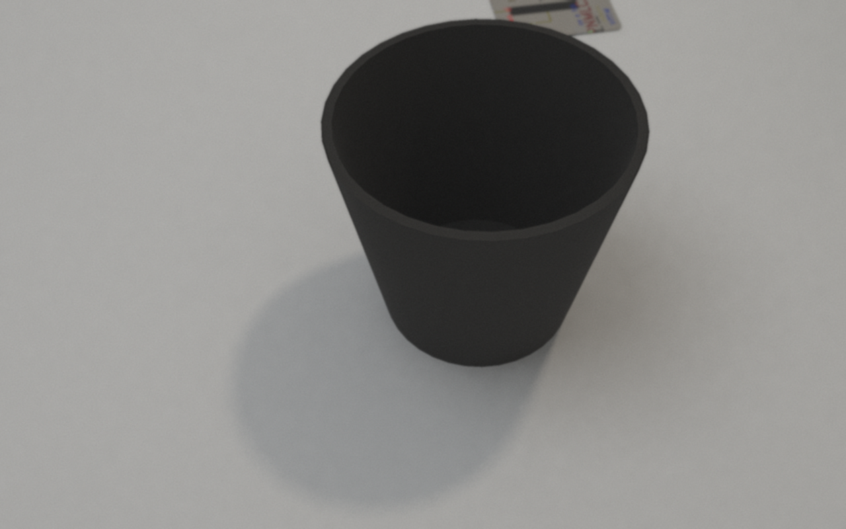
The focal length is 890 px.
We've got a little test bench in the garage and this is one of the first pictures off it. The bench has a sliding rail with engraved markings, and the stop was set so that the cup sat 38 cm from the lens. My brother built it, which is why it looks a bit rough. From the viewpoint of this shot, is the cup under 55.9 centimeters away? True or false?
True

